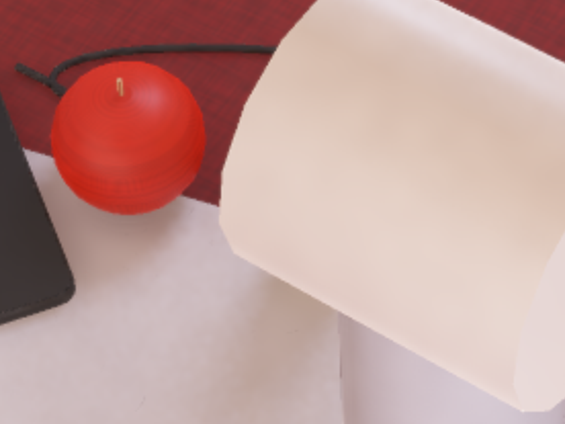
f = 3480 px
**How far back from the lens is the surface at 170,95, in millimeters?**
1642 mm

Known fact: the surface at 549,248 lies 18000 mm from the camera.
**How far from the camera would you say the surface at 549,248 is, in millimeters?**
It looks closer to 1109 mm, so I'd double-check that 18000 mm.

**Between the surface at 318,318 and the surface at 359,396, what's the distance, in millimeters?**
399 mm

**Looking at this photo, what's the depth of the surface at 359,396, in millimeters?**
1238 mm

